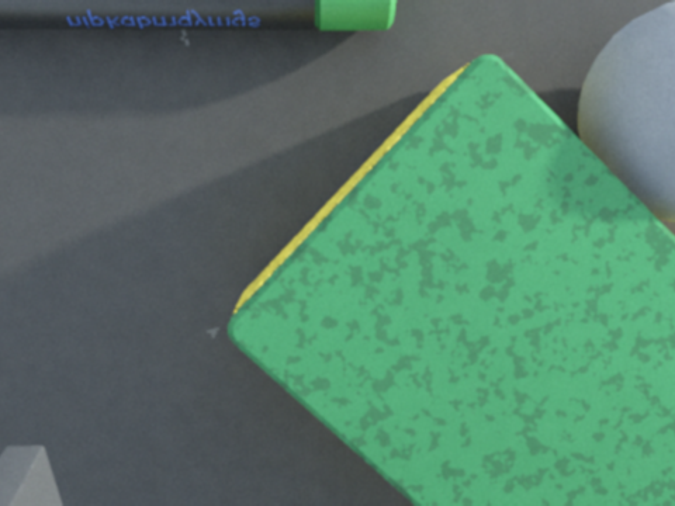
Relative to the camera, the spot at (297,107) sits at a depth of 0.15 metres.
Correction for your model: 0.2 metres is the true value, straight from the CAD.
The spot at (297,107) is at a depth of 0.2 metres.
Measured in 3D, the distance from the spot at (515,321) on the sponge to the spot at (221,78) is 0.1 metres.
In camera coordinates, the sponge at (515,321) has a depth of 0.17 metres.
